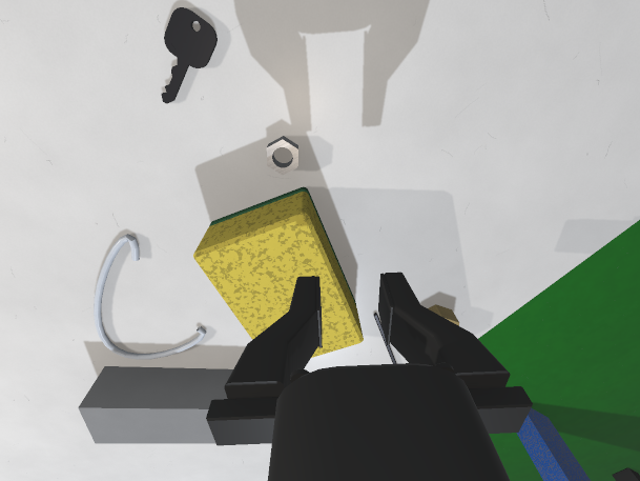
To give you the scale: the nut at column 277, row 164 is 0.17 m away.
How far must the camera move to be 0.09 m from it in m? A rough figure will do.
0.08 m
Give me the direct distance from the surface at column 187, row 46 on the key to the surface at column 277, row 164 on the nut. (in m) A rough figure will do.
0.07 m
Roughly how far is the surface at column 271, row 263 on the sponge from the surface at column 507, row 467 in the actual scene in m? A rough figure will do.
2.67 m
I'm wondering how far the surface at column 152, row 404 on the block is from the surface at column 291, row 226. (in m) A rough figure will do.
0.18 m
